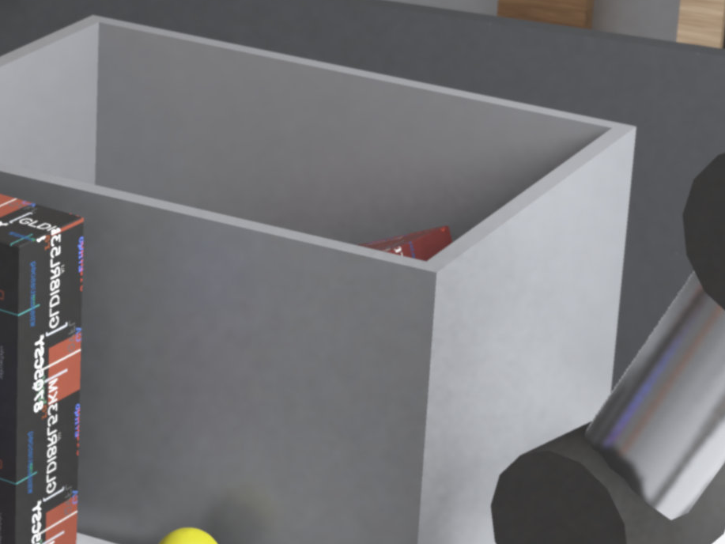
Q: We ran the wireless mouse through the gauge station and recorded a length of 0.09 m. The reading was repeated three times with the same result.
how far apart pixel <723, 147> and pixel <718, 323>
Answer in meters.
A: Somewhere around 0.84 m.
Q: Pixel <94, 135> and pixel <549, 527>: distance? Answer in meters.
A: Just about 0.61 m.
